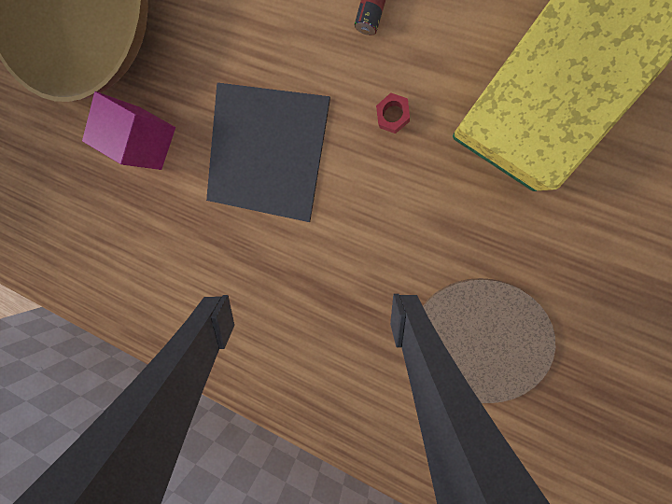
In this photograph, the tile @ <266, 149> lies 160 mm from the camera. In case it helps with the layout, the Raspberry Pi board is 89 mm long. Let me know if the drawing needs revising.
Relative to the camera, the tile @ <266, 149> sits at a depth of 160 mm.
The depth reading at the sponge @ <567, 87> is 109 mm.
